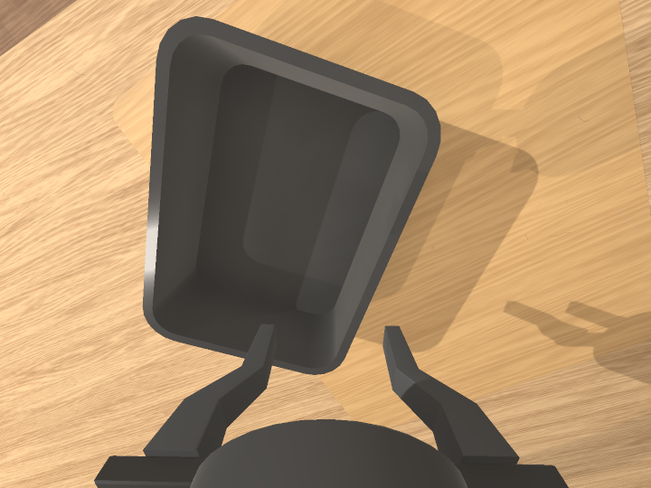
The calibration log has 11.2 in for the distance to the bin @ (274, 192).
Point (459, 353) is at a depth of 14.4 in.
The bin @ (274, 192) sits 11.2 in from the camera.
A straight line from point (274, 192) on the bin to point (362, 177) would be 3.6 in long.
